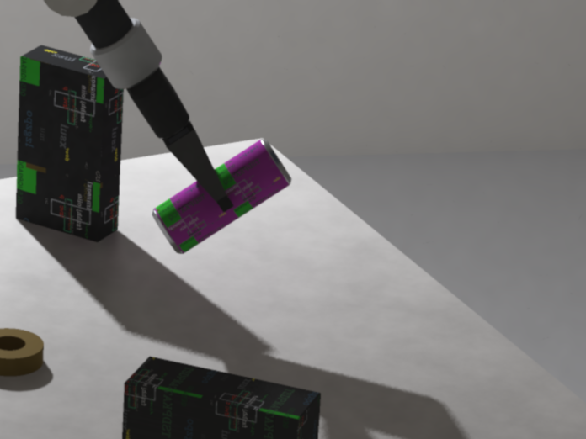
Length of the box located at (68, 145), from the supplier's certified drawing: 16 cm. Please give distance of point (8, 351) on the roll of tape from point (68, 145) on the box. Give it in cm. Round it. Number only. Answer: 29
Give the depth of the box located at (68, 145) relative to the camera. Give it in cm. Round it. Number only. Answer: 396
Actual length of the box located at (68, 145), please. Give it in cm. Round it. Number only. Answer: 16
